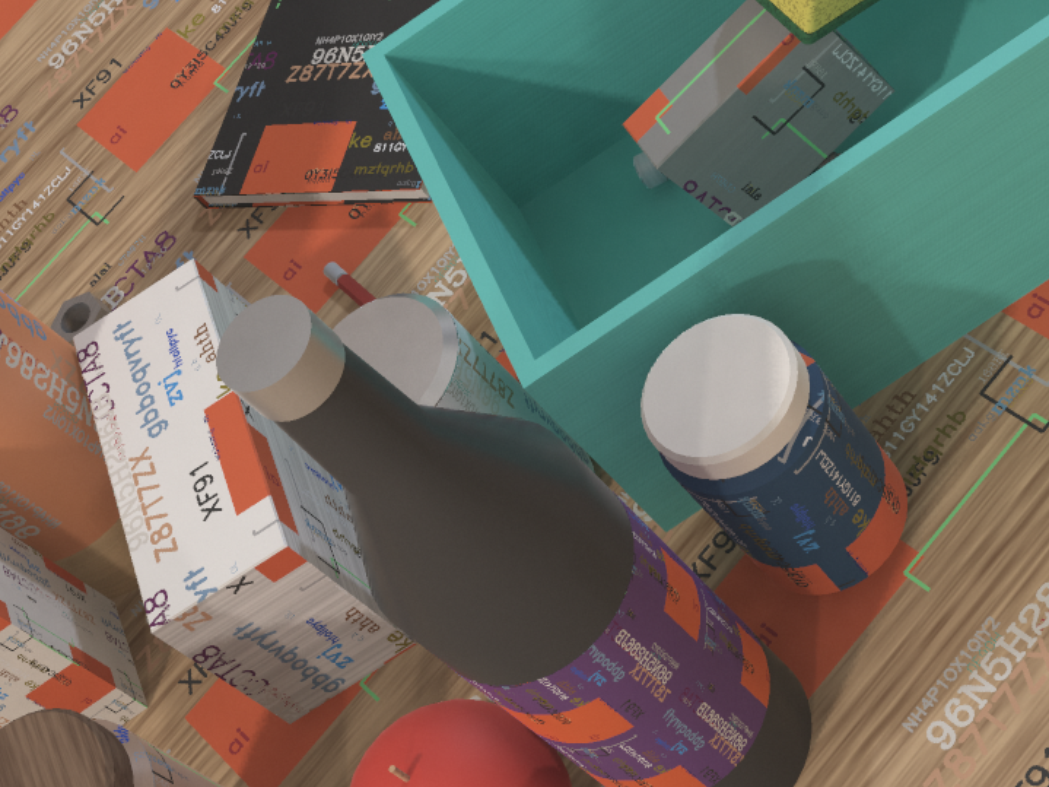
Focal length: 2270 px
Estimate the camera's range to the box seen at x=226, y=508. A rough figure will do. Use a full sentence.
The camera sees the box seen at x=226, y=508 at a depth of 87 cm.
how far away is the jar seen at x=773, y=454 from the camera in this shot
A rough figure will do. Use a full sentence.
The distance between the lens and the jar seen at x=773, y=454 is 77 cm.
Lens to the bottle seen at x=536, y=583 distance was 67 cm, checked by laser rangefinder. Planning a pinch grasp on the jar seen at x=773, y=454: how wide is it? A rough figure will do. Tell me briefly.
Measured across, the jar seen at x=773, y=454 comes to 6 cm.
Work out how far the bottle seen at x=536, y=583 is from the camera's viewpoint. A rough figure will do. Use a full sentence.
The camera is separated from the bottle seen at x=536, y=583 by 67 cm.
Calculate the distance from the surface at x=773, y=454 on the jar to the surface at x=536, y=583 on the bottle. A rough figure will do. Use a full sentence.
The distance from the surface at x=773, y=454 on the jar to the surface at x=536, y=583 on the bottle is 13 cm.
